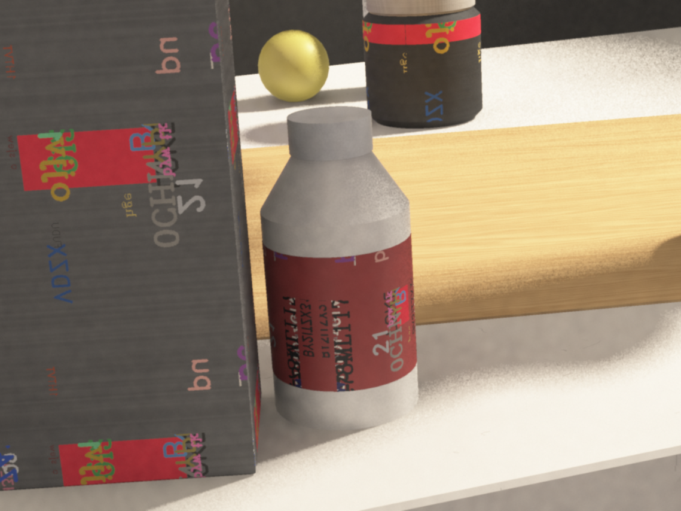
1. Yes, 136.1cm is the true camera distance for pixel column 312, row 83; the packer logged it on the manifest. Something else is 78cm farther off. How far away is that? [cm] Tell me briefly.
It works out to 214.1cm.
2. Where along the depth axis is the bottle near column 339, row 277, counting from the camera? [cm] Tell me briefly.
It's 60.1cm away.
